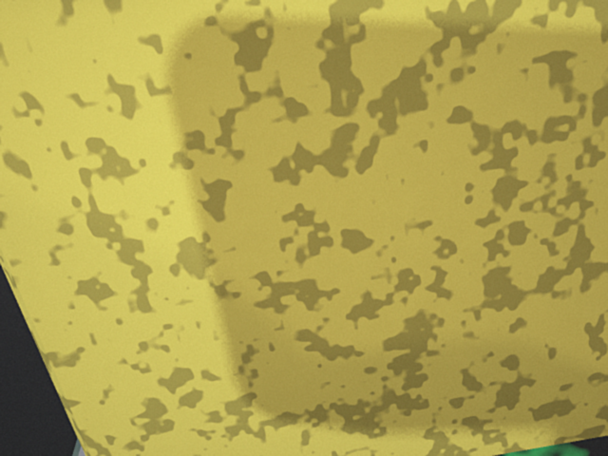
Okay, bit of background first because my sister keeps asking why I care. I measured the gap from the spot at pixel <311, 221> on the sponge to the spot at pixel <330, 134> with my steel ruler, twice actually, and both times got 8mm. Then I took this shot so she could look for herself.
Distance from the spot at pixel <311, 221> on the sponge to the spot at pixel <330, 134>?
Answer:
8mm
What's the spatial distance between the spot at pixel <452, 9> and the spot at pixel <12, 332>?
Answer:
92mm
